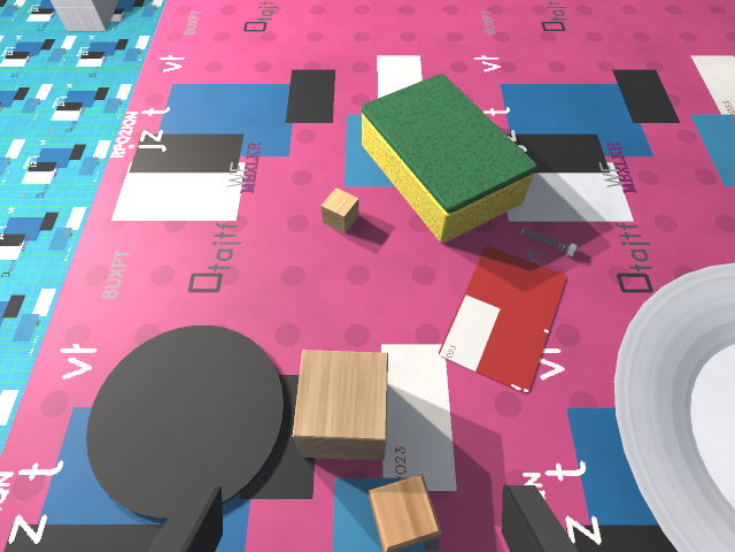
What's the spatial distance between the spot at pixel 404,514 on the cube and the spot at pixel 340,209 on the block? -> 183 mm
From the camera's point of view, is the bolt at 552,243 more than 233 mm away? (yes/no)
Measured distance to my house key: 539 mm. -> yes
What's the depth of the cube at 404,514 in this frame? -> 228 mm
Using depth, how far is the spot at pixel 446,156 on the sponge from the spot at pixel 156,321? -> 206 mm
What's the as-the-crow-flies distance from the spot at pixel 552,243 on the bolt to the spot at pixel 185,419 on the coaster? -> 245 mm
